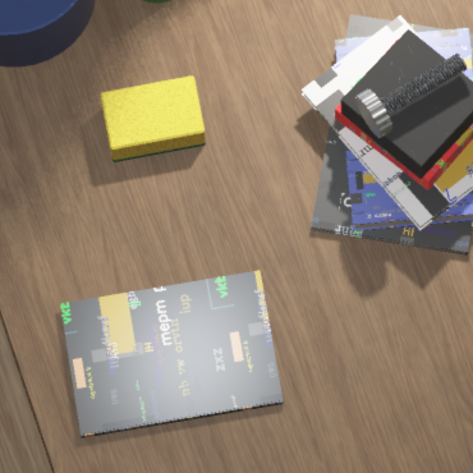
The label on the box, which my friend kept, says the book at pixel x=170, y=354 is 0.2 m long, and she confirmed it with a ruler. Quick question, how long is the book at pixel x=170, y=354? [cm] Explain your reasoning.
Real size = 20.0 cm (as stated)
Answer: 20.0 cm
